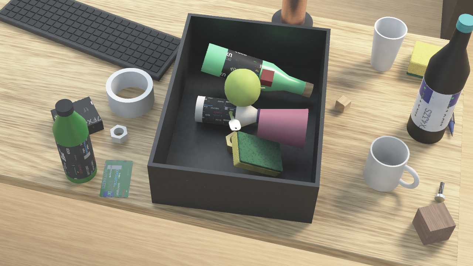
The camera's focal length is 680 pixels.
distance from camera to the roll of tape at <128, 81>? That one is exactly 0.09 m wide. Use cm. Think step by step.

Physical size = 9.0 cm (your figure)
Edge pixels: (107, 96), (153, 89)
Apparent size = sqrt((153 - 107)^2 + (96 - 89)^2) = 47 px
Depth = focal length * physical size / apparent size = 680 * 9.0 / 47 = 130.2 cm
